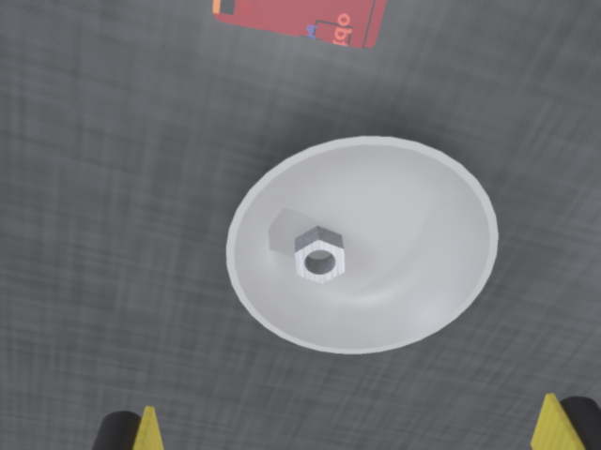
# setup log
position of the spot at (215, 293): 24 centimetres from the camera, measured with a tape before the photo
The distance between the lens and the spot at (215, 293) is 24 centimetres.
